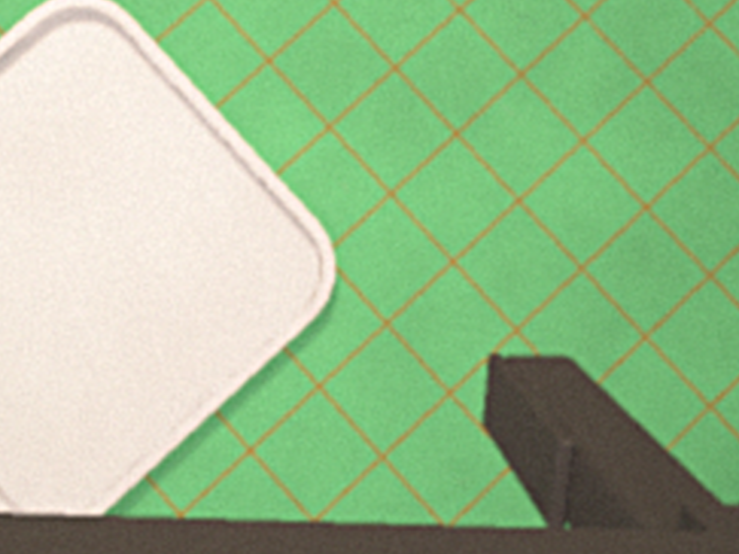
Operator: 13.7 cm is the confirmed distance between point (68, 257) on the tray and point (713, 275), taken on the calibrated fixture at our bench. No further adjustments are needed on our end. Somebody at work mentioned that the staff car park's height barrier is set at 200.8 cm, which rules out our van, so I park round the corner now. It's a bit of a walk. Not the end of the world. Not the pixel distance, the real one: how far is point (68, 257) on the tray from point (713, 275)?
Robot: 13.7 cm.
